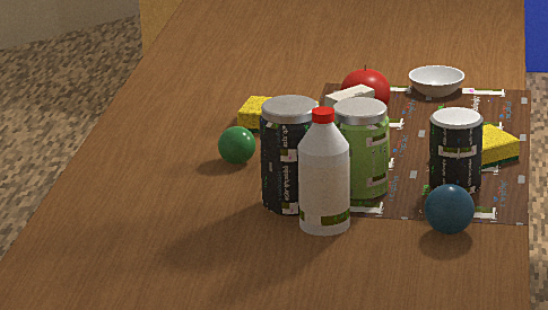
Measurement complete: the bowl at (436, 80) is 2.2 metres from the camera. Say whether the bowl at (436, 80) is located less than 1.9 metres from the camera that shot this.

No.

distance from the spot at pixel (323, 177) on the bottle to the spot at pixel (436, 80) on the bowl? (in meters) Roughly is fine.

0.5

